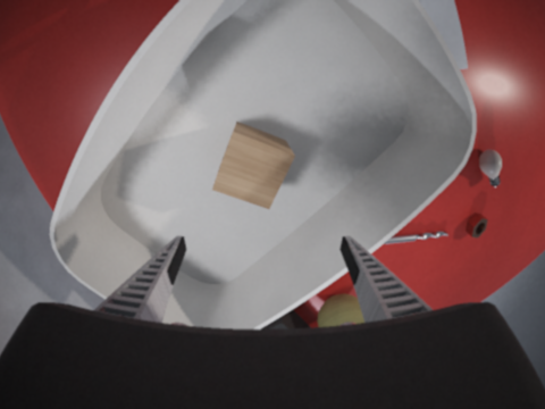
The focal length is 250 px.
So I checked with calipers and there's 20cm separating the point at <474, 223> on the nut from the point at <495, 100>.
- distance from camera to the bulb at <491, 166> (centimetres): 25
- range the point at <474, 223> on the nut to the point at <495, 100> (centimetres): 20
